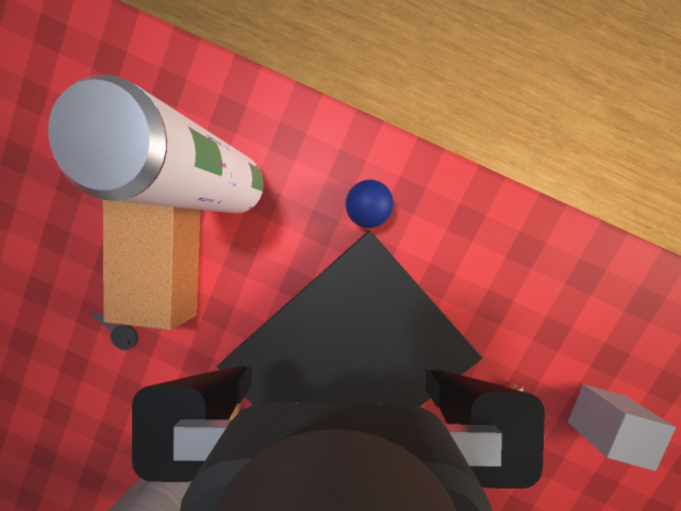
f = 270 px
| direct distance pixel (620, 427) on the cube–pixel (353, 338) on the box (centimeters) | 22.1 |
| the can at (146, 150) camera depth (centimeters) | 11.3 |
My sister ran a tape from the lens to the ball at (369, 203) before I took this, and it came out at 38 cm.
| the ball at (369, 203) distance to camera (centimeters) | 38 |
